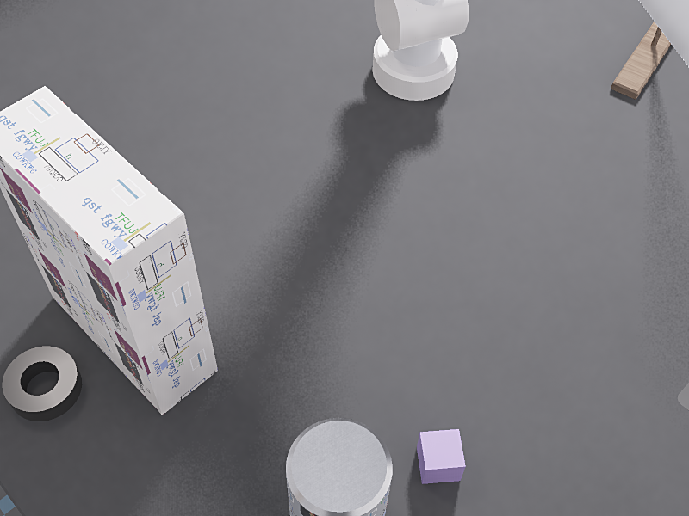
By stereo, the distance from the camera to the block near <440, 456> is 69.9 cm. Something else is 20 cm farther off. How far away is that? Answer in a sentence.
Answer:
It works out to 89.9 cm.
